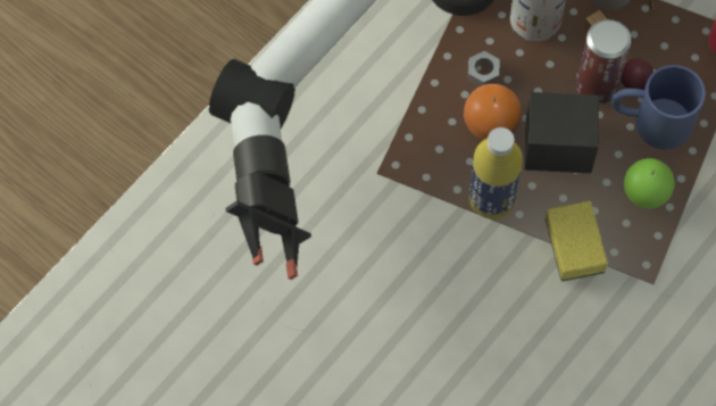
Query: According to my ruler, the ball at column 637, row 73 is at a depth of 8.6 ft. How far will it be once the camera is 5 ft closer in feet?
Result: 3.6 ft
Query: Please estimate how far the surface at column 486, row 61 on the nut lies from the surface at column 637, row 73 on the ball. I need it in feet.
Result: Approximately 0.7 ft
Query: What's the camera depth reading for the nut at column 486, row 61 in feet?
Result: Approximately 8.8 ft
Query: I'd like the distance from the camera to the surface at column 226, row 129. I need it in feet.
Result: Approximately 8.7 ft
